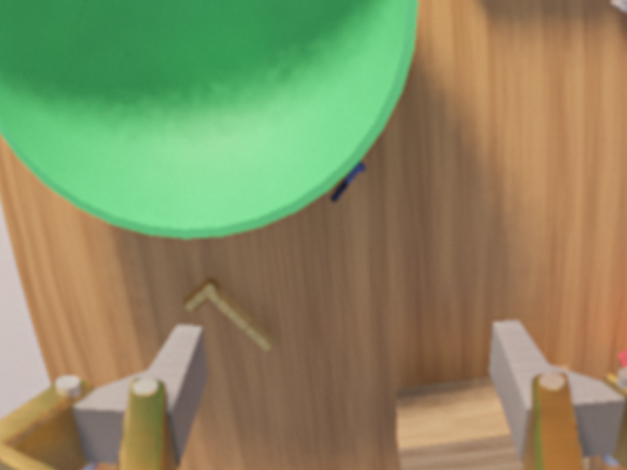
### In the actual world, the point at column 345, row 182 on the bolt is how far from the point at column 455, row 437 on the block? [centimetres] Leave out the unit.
10.5

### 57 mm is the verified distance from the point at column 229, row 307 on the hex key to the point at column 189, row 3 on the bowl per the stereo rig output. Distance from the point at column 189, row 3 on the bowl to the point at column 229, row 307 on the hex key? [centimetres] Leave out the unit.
5.7

